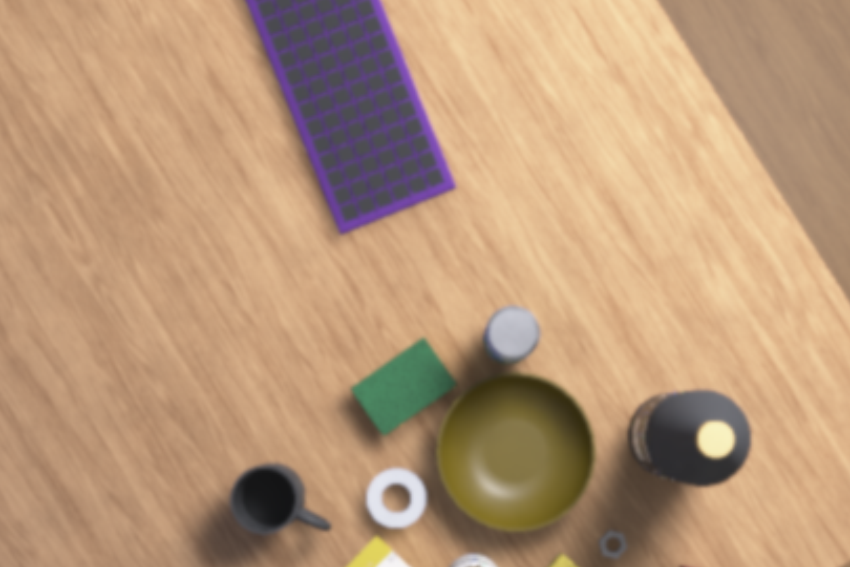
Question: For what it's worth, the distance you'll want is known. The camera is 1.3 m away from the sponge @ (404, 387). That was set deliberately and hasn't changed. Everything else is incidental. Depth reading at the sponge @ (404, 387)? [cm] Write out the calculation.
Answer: Depth ≈ 130.0 cm (as stated)
So the depth is 130.0 cm.
